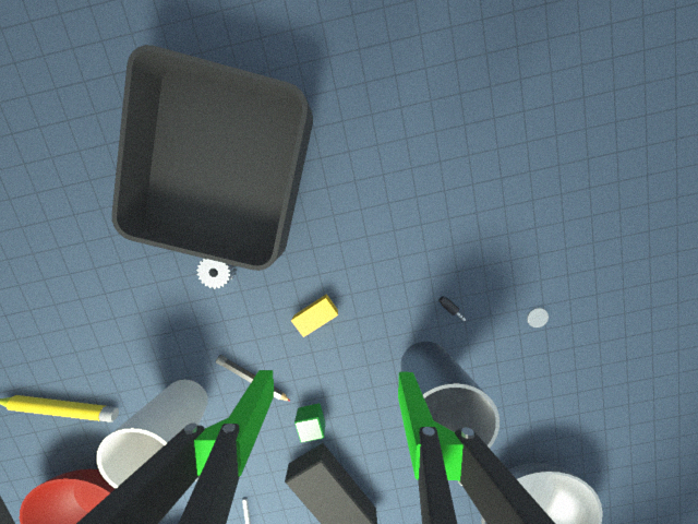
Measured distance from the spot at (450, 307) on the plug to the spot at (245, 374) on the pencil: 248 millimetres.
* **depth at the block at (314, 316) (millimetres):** 369
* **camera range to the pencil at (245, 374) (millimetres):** 391
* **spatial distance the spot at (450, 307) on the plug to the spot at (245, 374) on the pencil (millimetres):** 248
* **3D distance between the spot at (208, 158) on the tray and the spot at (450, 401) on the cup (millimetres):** 363
